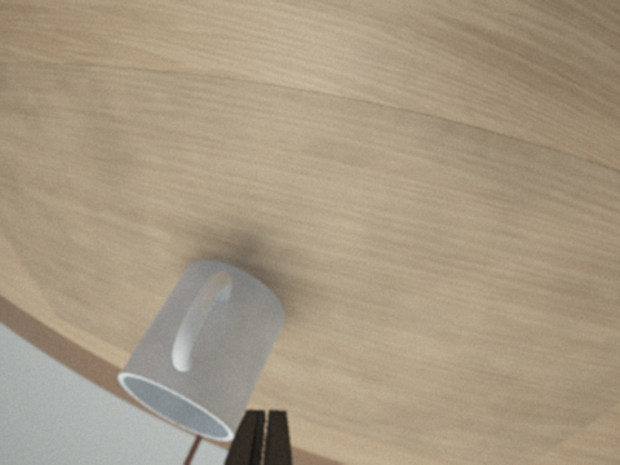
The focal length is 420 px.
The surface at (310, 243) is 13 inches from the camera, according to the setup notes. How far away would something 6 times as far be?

It works out to 78 inches.

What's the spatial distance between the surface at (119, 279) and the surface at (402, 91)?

16.7 inches

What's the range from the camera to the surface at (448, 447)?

21.2 inches from the camera.

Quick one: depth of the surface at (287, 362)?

It's 19.2 inches away.

